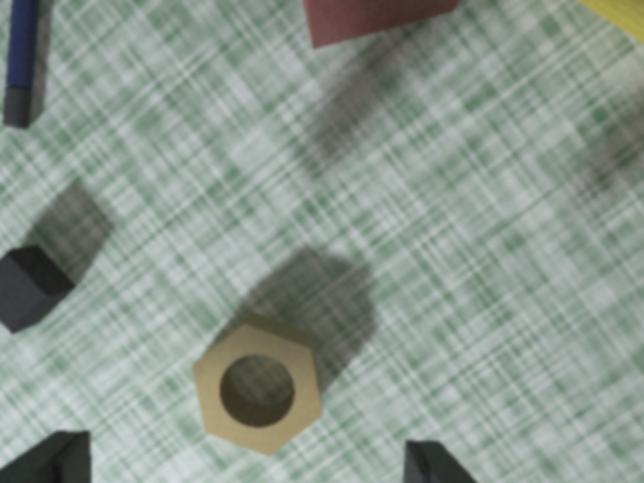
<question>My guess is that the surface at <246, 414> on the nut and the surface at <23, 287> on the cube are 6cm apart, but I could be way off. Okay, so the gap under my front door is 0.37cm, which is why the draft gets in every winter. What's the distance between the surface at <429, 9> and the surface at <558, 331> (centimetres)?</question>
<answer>Somewhere around 11cm.</answer>
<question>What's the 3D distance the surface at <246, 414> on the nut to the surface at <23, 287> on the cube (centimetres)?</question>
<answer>They're about 8cm apart.</answer>
